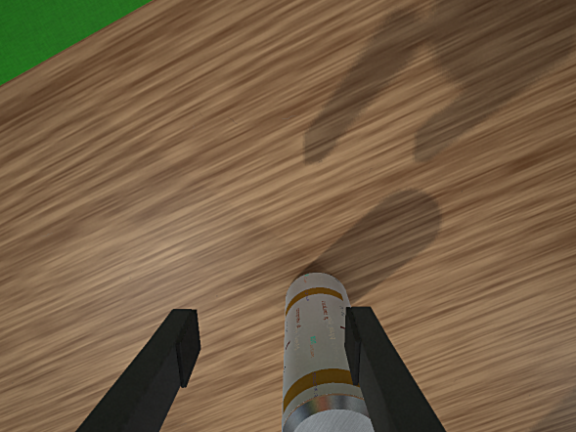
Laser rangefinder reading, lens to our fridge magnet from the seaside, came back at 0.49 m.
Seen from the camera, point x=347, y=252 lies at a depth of 0.275 m.
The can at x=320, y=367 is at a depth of 0.173 m.
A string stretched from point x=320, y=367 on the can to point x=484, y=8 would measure 0.256 m.
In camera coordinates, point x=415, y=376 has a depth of 0.311 m.
